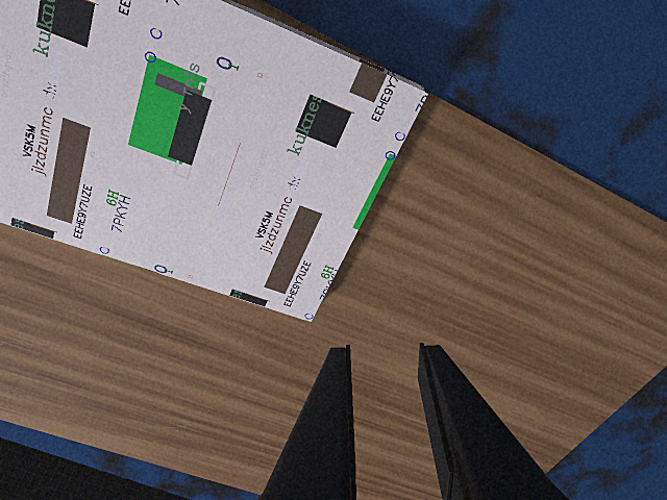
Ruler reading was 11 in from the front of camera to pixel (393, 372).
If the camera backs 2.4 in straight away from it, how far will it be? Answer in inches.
13.4
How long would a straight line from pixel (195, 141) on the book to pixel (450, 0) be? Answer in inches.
4.2
